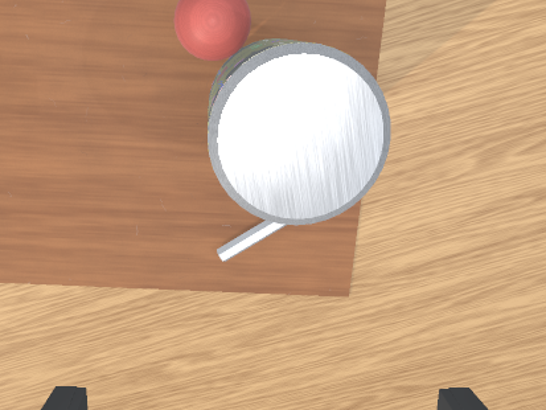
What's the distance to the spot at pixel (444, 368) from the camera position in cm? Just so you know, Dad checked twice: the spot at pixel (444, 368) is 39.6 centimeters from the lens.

39.6 centimeters

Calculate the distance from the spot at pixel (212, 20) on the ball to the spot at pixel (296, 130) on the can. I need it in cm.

about 8.6 centimeters

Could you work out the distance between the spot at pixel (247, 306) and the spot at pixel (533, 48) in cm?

about 21.9 centimeters

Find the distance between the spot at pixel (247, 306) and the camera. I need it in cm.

about 37 centimeters

